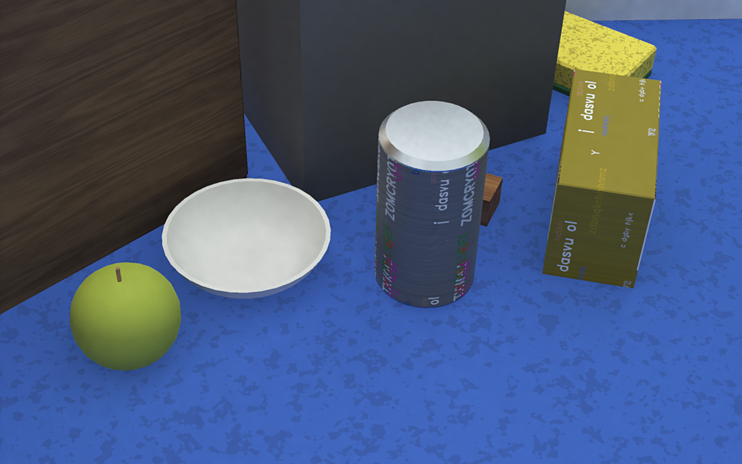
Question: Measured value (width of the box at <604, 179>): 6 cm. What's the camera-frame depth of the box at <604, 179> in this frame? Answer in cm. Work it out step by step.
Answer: Physical span = 6.0 cm, as given
Edges: (557, 171), (655, 185)
Apparent span = √((655 - 557)² + (185 - 171)²) = 99 px
Focal length ≈ 1160 px
Depth = focal length · physical span / apparent span = 1160 · 6.0 / 99 = 70.3 cm
